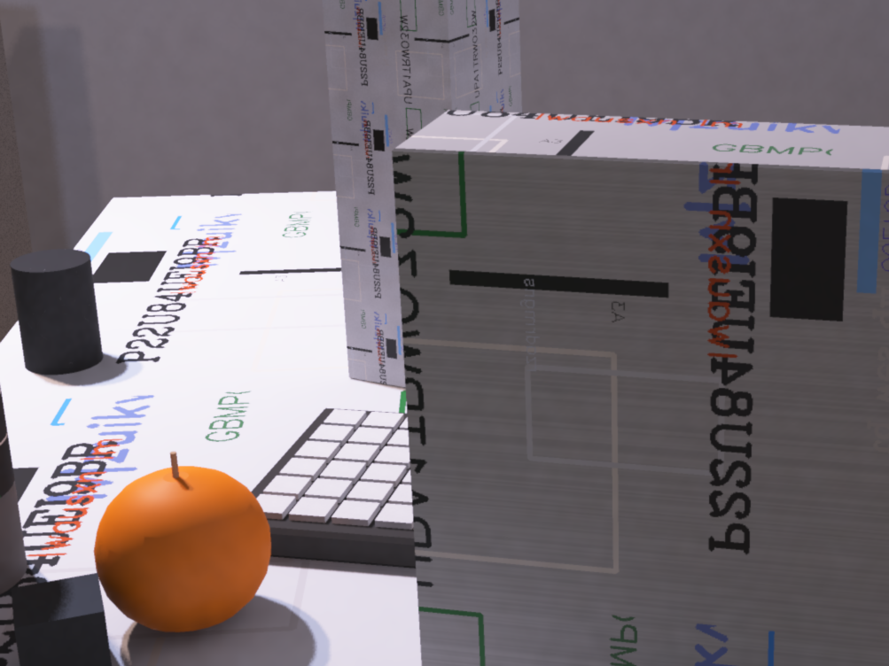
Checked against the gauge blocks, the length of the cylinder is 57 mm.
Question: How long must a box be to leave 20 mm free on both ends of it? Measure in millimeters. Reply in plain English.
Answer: That would be 97 mm.

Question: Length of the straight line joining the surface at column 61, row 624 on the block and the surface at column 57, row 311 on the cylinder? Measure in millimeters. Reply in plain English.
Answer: 277 mm

